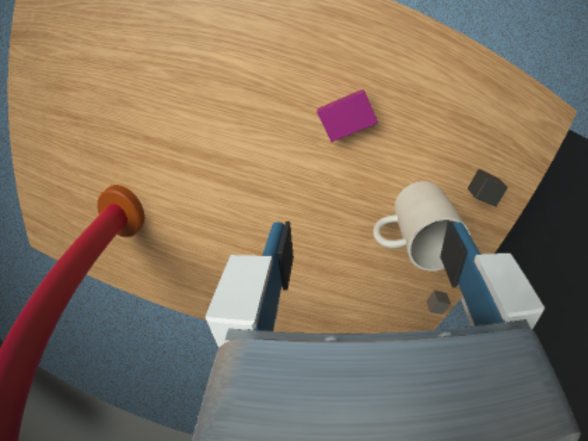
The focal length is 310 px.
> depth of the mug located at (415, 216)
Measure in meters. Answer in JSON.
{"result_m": 0.347}
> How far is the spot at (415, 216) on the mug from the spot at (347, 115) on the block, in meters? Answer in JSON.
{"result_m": 0.143}
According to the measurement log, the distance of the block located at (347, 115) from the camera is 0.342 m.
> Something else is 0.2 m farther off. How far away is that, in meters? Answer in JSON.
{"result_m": 0.542}
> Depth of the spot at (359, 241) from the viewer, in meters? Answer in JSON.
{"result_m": 0.461}
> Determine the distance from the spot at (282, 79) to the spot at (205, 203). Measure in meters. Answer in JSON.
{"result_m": 0.213}
